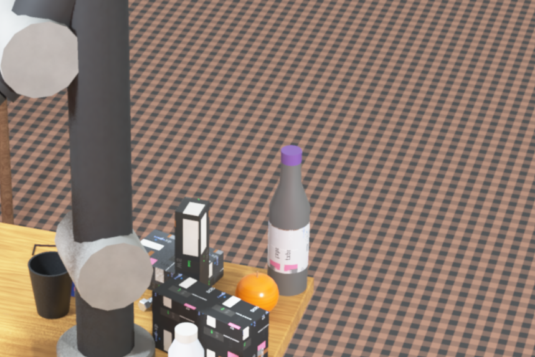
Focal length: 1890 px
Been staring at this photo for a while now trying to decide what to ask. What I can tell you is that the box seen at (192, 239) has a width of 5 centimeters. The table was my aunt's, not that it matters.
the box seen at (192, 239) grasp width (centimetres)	5
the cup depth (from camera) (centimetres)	279
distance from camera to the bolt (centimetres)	285
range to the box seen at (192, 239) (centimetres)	275
